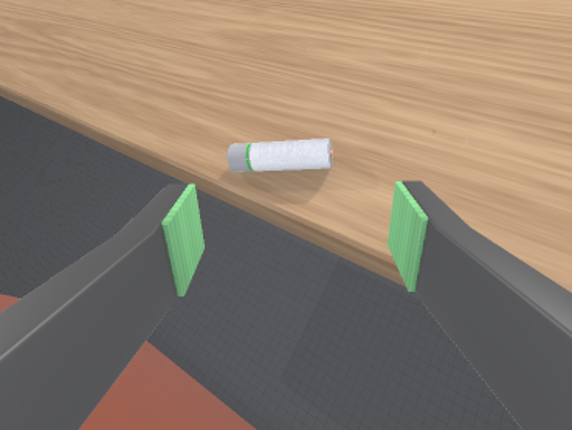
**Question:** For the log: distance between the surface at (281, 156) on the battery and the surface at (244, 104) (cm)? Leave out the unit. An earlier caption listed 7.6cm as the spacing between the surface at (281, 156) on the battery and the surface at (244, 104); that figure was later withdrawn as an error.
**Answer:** 6

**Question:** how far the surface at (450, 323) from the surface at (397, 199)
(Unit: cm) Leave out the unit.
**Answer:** 3.6

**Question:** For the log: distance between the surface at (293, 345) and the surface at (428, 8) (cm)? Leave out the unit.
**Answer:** 90.6

